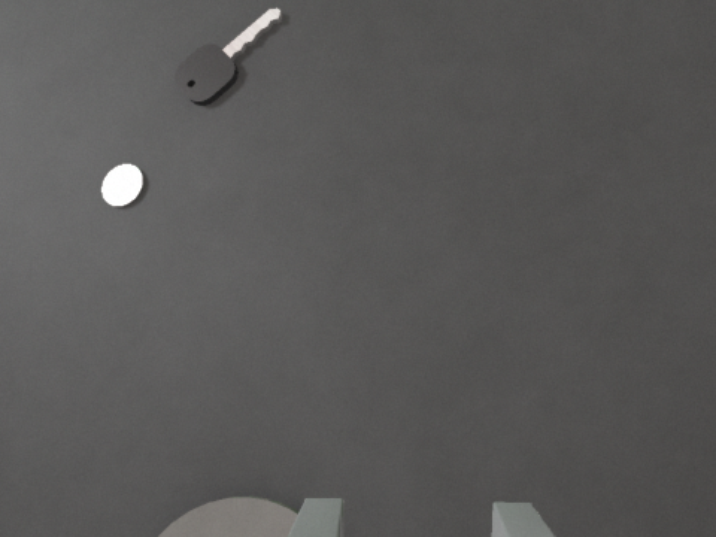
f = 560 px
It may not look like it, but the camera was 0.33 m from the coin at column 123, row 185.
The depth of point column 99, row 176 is 0.339 m.
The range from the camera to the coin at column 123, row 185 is 0.33 m.
